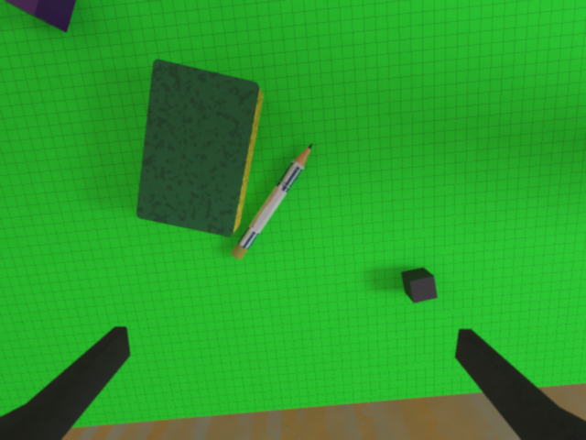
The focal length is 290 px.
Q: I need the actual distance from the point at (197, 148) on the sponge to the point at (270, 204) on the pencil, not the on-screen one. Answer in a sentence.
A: They're about 6.9 centimetres apart.
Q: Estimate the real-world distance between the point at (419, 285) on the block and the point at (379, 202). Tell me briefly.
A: 7.6 centimetres or so.
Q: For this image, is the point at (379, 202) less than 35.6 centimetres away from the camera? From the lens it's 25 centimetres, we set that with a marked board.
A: yes
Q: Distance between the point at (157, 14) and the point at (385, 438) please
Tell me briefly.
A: Straight line: 68.2 centimetres.
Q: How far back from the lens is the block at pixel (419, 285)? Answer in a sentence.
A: The depth is 24.4 centimetres.
